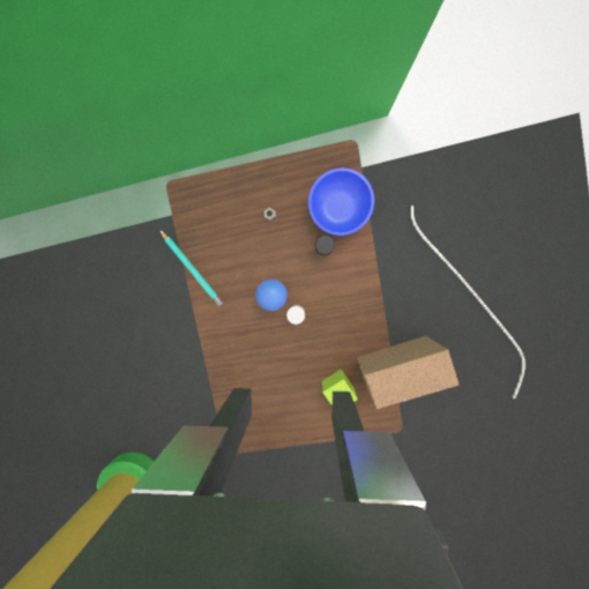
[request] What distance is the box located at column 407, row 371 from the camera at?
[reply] 280 mm.
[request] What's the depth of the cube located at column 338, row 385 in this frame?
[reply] About 315 mm.
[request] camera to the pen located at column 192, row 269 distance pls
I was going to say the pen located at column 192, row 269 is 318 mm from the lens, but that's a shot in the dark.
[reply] 338 mm from the camera.
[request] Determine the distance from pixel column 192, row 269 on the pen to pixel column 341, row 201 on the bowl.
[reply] I'd say 216 mm.
